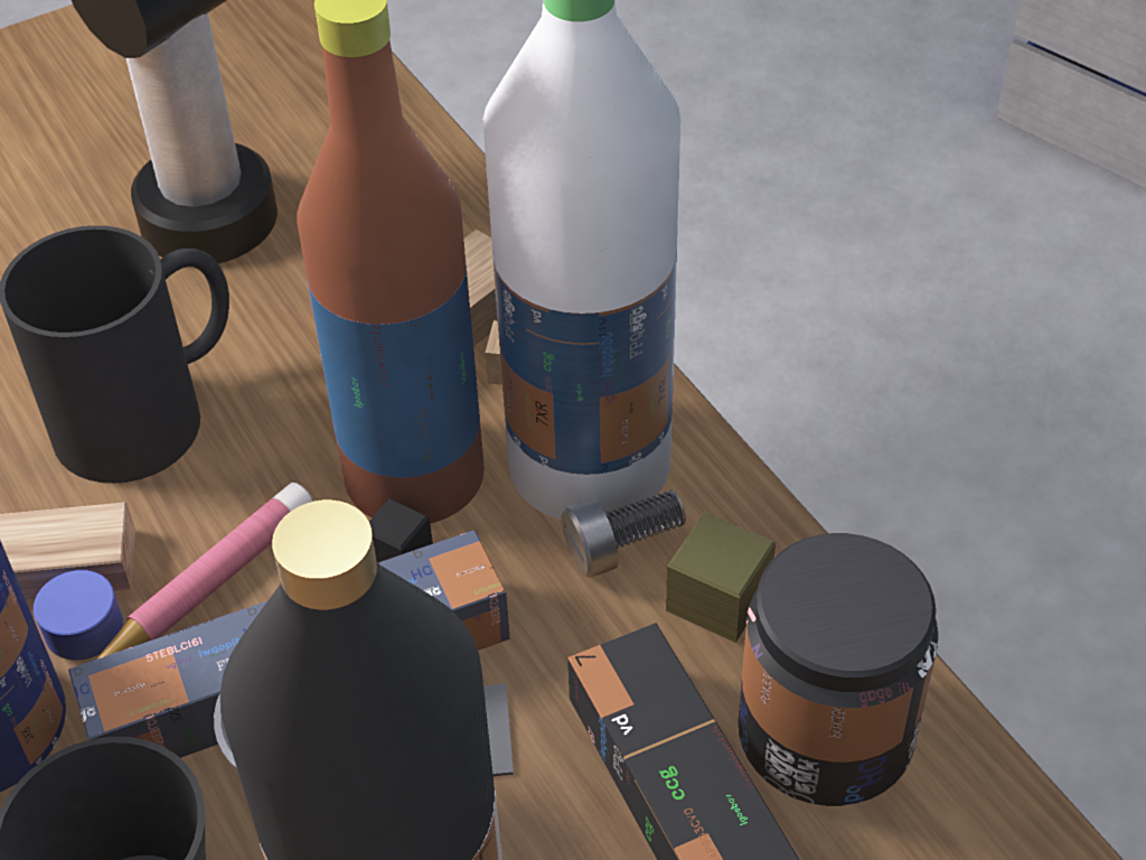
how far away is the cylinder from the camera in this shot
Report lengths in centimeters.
88.1 cm.
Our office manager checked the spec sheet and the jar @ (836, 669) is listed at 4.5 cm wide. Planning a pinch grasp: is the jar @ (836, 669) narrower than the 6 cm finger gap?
Yes.
